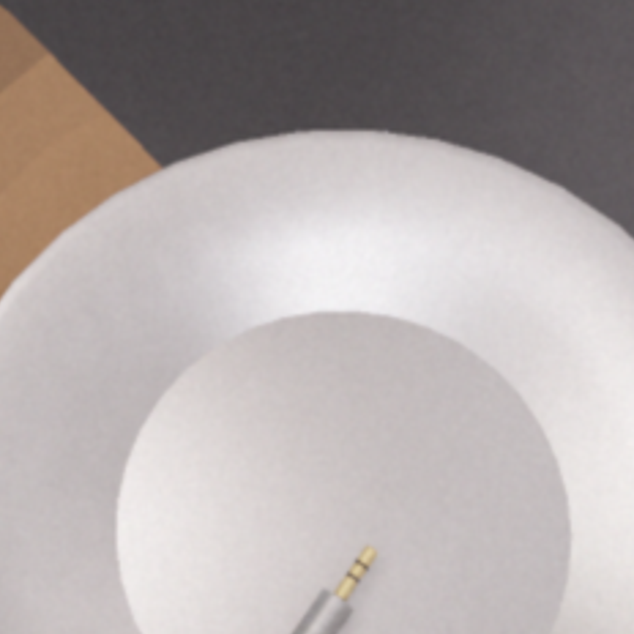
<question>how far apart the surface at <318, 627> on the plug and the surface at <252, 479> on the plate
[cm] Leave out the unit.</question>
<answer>3.9</answer>
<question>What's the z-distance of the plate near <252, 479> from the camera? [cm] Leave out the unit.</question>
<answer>21.5</answer>
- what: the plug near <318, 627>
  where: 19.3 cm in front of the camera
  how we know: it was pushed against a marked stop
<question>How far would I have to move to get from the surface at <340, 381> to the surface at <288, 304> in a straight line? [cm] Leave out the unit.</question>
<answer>2.4</answer>
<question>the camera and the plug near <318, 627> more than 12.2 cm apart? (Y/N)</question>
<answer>Y.</answer>
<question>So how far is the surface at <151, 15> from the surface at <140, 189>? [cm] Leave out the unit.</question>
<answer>7.2</answer>
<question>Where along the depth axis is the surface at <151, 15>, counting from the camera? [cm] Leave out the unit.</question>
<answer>27.1</answer>
